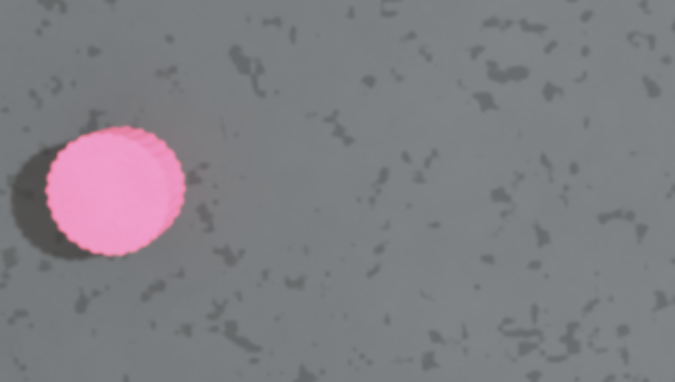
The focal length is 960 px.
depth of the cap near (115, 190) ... 216 millimeters
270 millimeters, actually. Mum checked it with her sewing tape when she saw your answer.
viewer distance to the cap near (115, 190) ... 270 millimeters
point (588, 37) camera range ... 270 millimeters
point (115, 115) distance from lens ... 285 millimeters
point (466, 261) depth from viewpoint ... 283 millimeters
